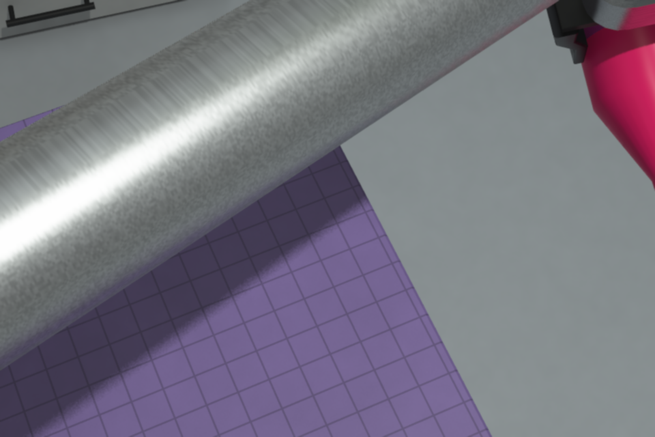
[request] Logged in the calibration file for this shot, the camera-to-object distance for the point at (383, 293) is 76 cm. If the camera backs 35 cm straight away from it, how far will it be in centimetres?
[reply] It works out to 111 cm.
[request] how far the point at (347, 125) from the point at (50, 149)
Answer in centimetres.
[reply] 9.4 cm
